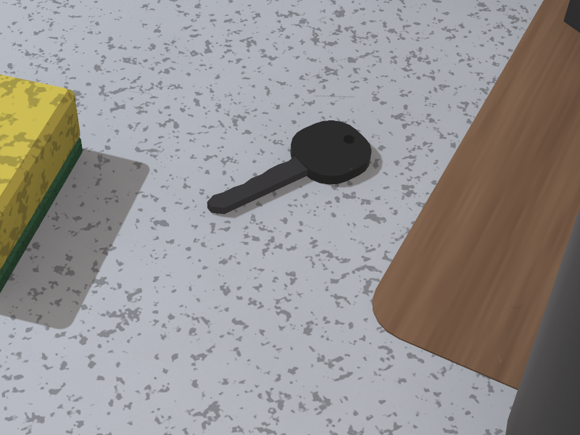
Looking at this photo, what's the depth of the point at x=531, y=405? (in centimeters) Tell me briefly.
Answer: Looks like 21.6cm.
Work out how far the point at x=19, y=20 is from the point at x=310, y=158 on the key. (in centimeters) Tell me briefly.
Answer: approx 12.4cm
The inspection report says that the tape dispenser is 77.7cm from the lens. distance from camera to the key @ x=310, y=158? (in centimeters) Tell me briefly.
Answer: Roughly 31.3cm from the viewpoint.
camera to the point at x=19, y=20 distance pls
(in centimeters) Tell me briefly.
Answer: Approximately 35.8cm.
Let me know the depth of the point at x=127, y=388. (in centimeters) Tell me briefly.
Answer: Maybe 25.8cm.
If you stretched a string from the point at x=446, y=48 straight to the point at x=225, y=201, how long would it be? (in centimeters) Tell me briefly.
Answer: It's about 11.1cm.
